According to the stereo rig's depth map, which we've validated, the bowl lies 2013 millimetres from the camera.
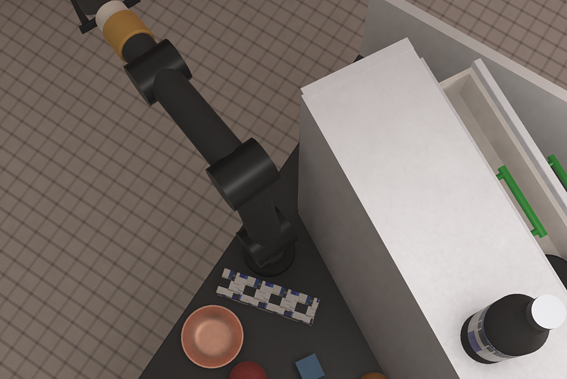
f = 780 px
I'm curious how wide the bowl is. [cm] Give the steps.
Distance = 201.3 cm (your figure)
Endpoints: (181, 336), (242, 336)
Size in pixels = 242 − 181 = 61 px
Actual size = distance × size in pixels / focal length = 201.3 × 61 / 780 = 15.7 cm
